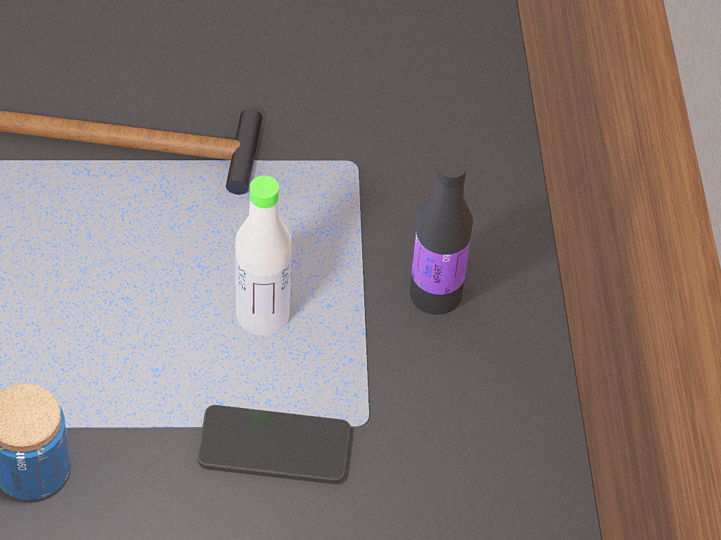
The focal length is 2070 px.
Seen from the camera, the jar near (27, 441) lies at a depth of 2.1 m.
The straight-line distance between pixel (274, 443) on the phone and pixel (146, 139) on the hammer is 0.4 m.
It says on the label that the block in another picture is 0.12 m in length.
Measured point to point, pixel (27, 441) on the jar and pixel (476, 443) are 0.5 m apart.
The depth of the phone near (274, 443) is 2.2 m.
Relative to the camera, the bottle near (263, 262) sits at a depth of 2.2 m.
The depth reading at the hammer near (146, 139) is 2.4 m.
